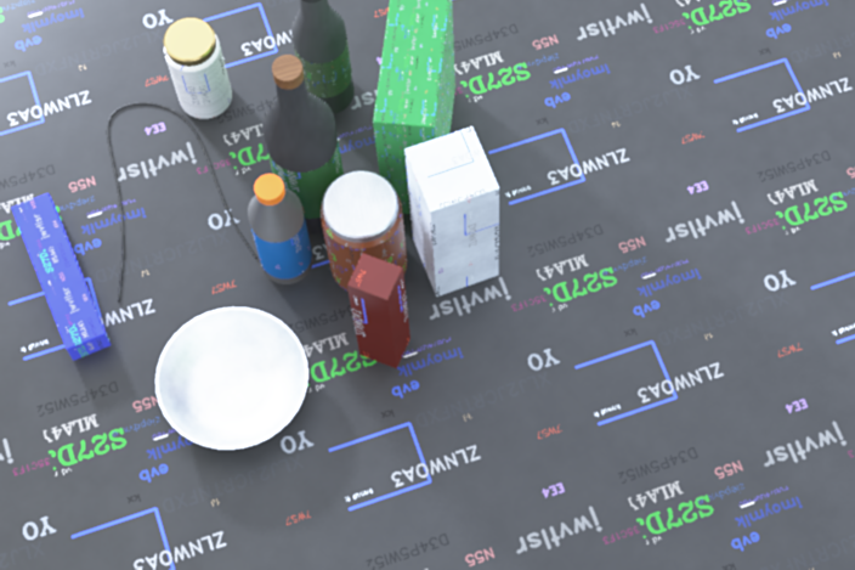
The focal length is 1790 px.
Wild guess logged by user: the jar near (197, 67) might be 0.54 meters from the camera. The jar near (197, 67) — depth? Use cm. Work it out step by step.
Actual size ≈ 6.0 cm
Edge pixels: (171, 76), (222, 60)
Size in pixels = √((222 - 171)² + (76 - 60)²) = 53 px
Distance = focal length · actual size / size in pixels = 1790 · 6.0 / 53 = 202.6 cm
